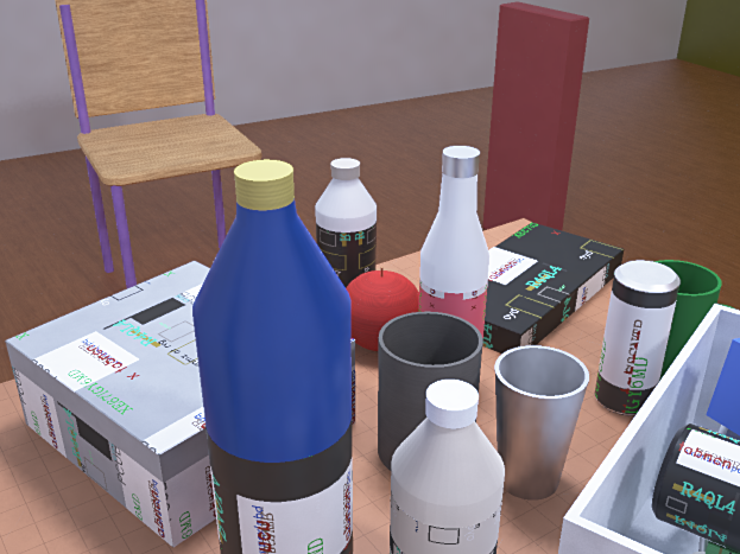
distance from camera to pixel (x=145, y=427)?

59.1 cm

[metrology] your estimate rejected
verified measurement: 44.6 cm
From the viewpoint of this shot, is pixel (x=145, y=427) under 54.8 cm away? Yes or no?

Yes

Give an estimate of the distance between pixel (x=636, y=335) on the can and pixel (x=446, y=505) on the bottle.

23 cm

